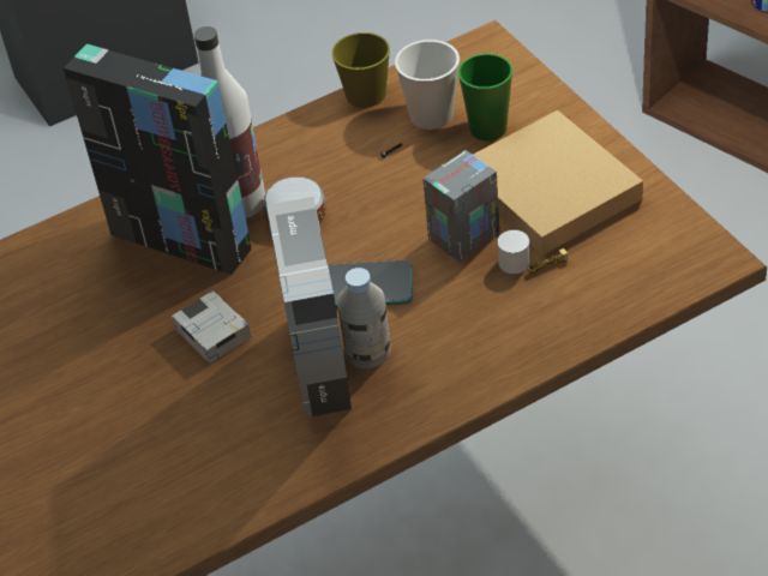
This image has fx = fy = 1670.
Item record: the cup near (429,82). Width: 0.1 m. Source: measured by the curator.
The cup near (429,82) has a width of 0.1 m.
